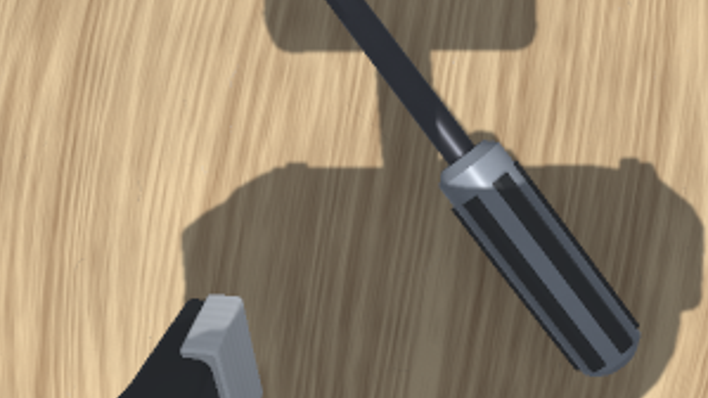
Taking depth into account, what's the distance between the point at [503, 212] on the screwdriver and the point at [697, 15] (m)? Straight-line distance, the point at [503, 212] on the screwdriver to the point at [697, 15]: 0.093 meters.
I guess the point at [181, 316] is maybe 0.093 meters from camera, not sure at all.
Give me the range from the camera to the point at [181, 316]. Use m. Seen from the camera, the point at [181, 316] lies at a depth of 0.101 meters.
